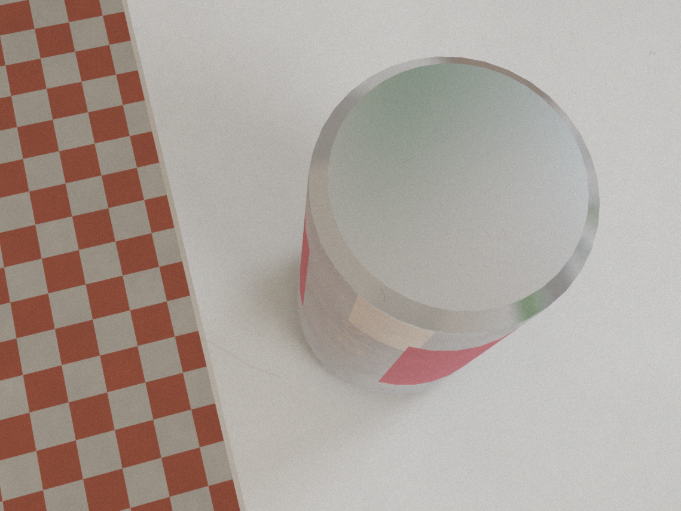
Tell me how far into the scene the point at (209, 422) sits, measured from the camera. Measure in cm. Estimated at 111.4 centimeters.
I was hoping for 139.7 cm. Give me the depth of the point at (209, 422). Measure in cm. 111.4 centimeters from the camera.
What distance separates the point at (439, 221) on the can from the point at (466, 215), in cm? Just about 0.6 centimeters.
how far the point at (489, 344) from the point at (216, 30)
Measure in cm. Around 18.3 centimeters.
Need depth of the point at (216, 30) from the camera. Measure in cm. Roughly 32.4 centimeters.
